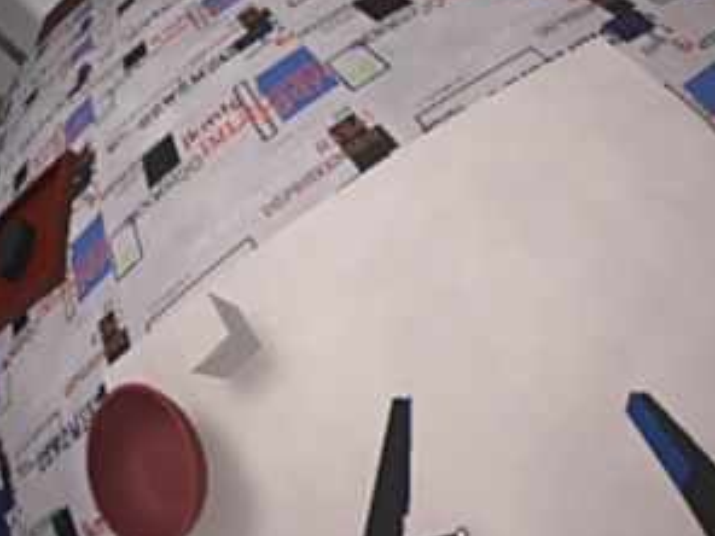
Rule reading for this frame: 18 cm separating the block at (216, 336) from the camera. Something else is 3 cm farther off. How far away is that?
21 cm.
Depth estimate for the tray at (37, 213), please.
33 cm.
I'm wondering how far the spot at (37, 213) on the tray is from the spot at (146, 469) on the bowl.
28.1 cm.
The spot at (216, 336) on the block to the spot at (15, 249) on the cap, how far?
26.6 cm.
